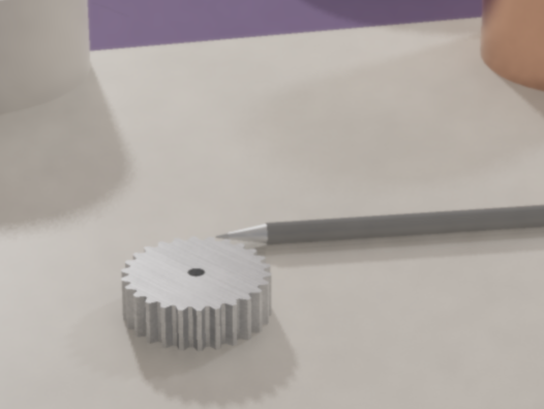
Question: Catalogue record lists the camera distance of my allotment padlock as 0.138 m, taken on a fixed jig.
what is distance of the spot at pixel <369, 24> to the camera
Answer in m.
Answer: 0.895 m

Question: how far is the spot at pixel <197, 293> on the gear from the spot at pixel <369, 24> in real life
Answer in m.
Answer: 0.269 m

